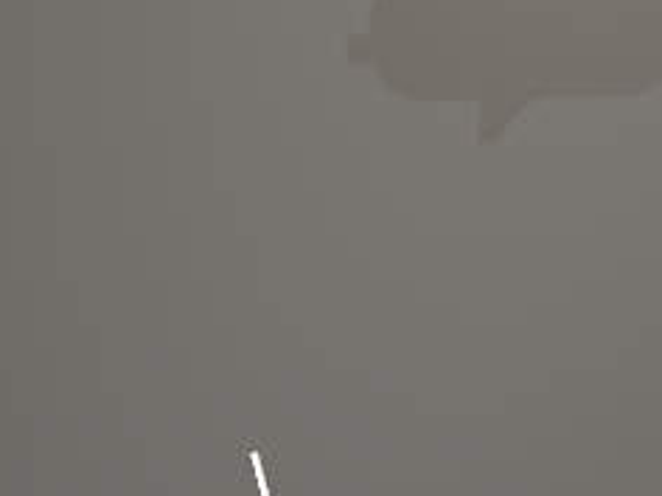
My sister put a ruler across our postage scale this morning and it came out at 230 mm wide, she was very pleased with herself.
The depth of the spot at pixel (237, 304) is 367 mm.
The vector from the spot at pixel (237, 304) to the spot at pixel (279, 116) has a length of 92 mm.
